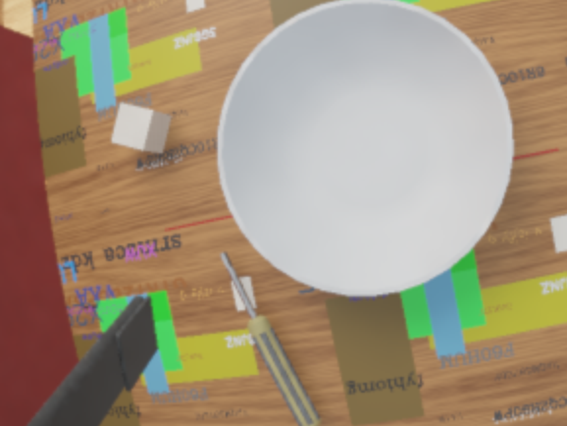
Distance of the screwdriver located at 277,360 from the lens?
13.8 inches.
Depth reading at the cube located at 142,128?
14.2 inches.
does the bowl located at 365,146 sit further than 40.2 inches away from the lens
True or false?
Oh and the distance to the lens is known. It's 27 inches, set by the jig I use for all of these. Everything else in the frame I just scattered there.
False.
